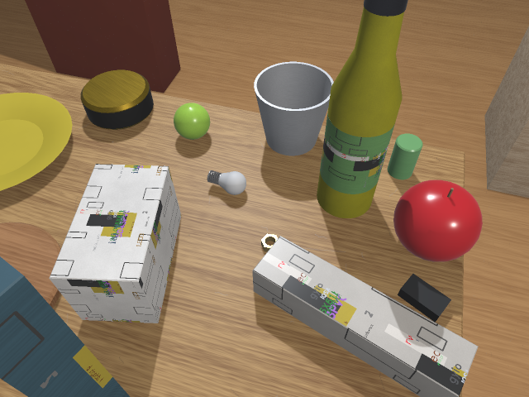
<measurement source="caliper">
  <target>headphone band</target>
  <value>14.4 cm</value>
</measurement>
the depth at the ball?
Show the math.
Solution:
Physical span ≈ 4.1 cm
Opposite edges: (173, 121), (209, 121)
Apparent span = 209 − 173 = 36 px
Focal length ≈ 440 px
Depth = focal length × physical span ÷ apparent span = 440 × 4.1 ÷ 36 = 50.1 cm
